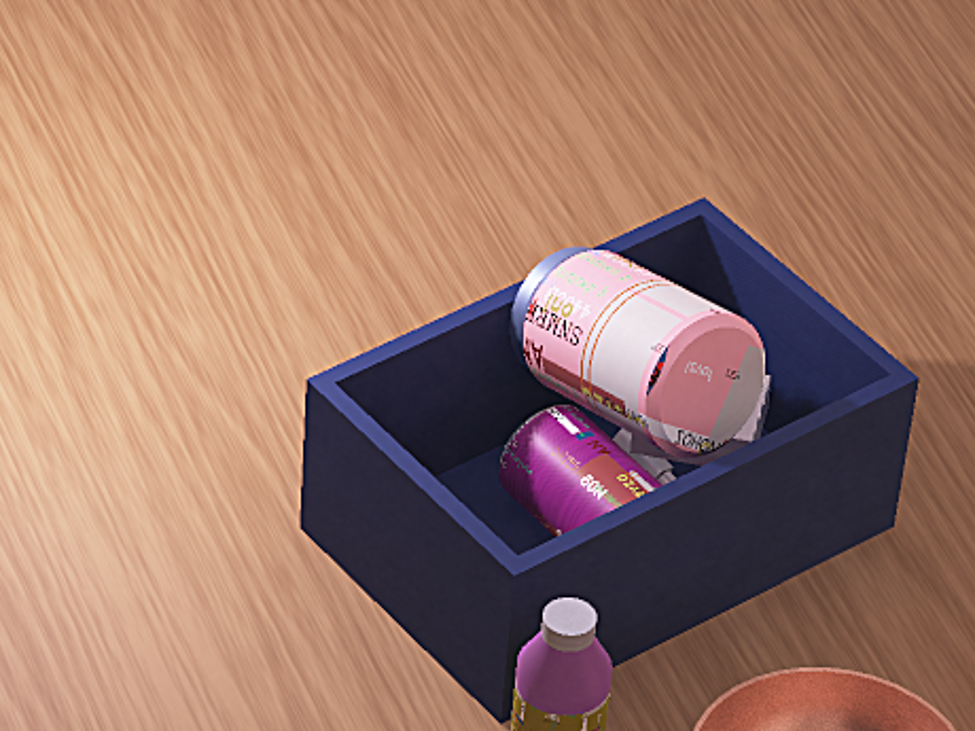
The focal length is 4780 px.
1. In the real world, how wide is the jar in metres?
0.09 m
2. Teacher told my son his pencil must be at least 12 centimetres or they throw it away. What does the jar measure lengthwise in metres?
0.16 m
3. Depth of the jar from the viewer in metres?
2.76 m
